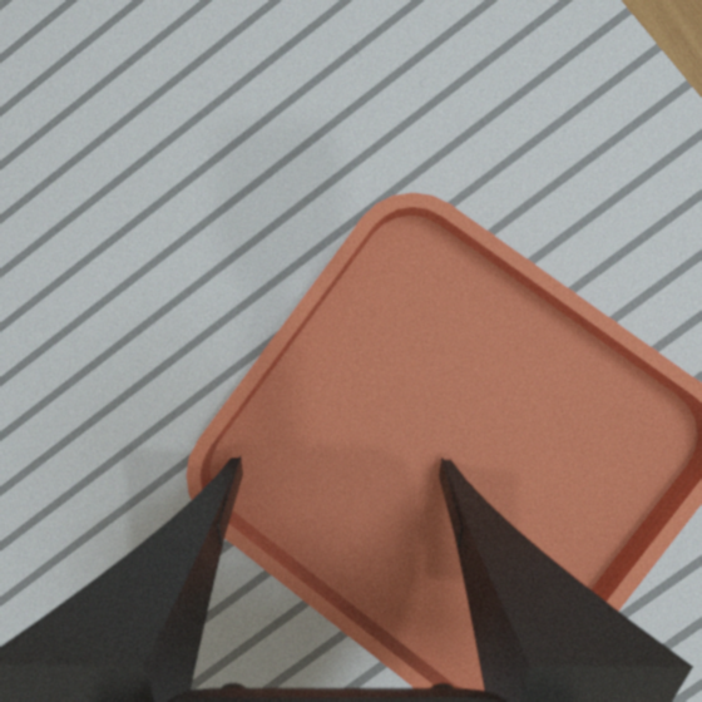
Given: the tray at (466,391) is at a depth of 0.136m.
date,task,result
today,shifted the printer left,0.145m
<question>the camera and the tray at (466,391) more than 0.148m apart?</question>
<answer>No.</answer>
